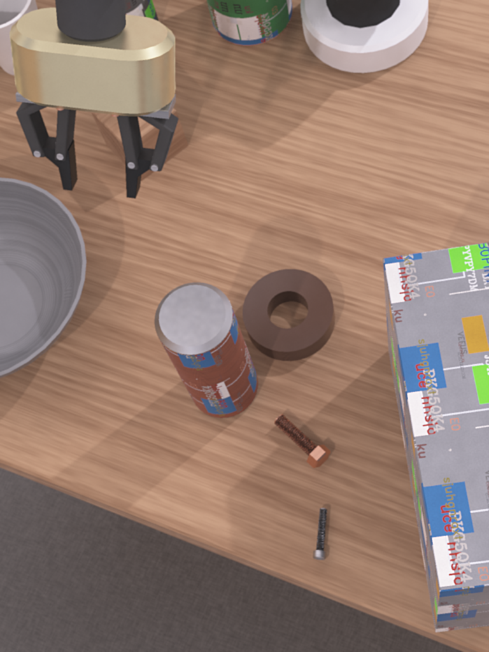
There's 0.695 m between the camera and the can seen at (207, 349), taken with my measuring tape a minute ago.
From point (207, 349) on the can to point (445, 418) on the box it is 0.162 m.
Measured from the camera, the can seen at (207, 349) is 0.695 m away.
